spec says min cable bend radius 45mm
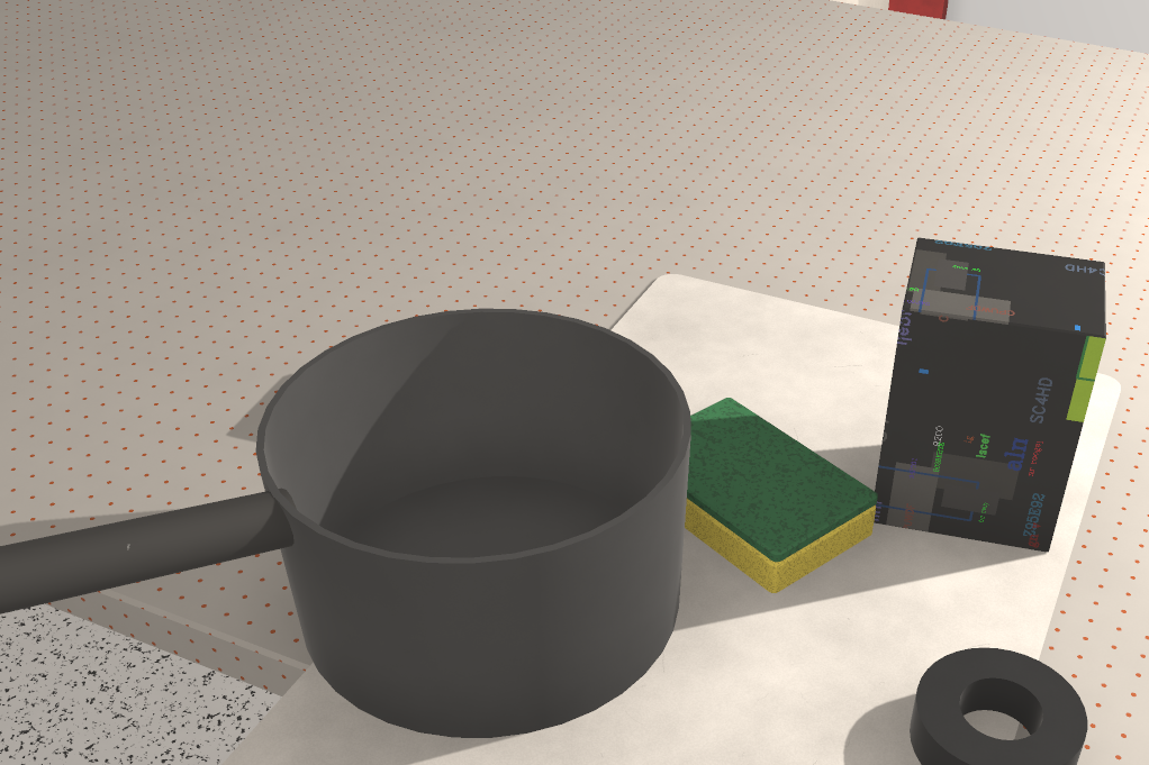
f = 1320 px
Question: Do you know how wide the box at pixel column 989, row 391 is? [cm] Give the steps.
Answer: Distance ≈ 56.7 cm
Opposite edges: (892, 376), (1086, 408)
Size in pixels = √((1086 - 892)² + (408 - 376)²) = 197 px
Real size = distance × size in pixels / focal length = 56.7 × 197 / 1320 = 8.5 cm
